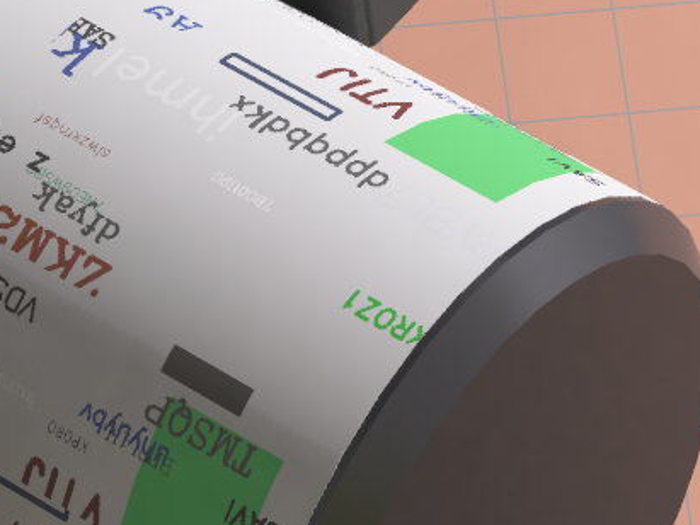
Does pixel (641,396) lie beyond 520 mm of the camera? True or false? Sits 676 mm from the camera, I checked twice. true
